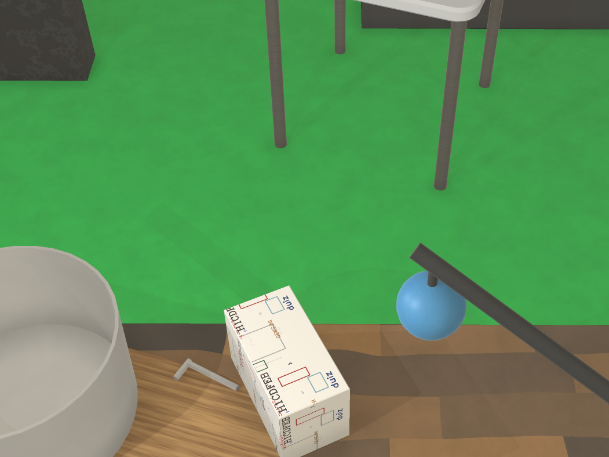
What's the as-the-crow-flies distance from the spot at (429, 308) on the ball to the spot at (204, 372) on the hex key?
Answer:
55.8 centimetres or so.
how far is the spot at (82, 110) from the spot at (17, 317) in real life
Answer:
Looks like 133.6 centimetres.
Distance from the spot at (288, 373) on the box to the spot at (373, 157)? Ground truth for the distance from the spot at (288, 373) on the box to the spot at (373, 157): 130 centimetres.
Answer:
I get 130 centimetres.
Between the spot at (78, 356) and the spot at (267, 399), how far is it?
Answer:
22.2 centimetres
